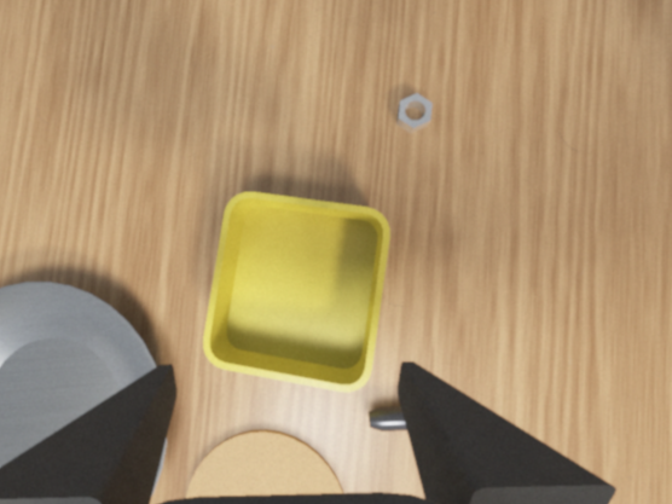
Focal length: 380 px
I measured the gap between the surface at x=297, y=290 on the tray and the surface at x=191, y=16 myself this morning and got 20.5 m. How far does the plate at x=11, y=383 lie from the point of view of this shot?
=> It's 23.8 cm away.
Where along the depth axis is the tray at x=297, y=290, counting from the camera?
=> 24 cm or so.
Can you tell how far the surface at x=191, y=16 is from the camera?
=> 24.9 cm.
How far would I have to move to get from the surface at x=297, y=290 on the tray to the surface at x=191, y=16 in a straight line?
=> It looks closer to 20.5 cm, so I'd double-check that 20.5 m.
